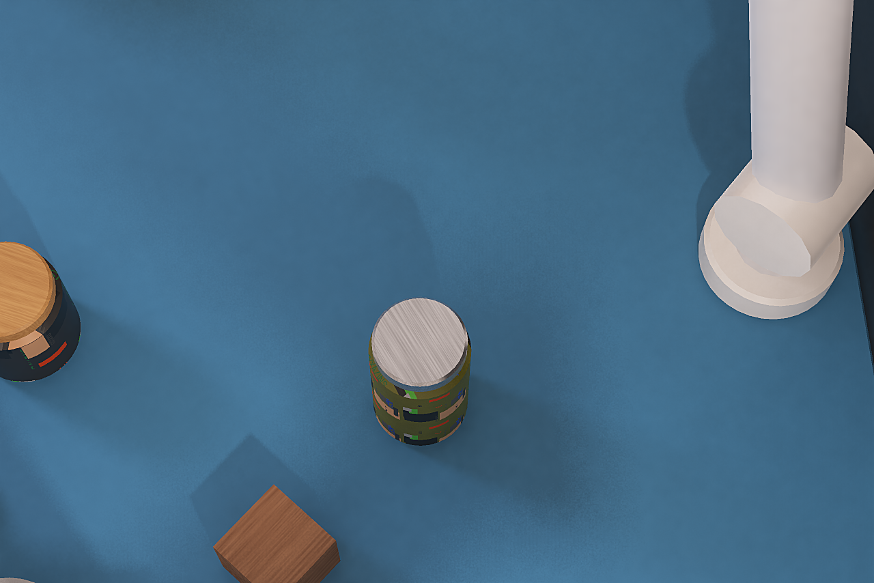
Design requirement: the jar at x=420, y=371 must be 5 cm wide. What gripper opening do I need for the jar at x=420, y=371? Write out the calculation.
Depth: about 110.9 cm
Edge pixels: (370, 371), (469, 371)
Apparent span = 469 - 370 = 99 px
Focal length: about 1610 px
Physical span = depth * apparent span / focal length = 110.9 * 99 / 1610 = 6.8 cm
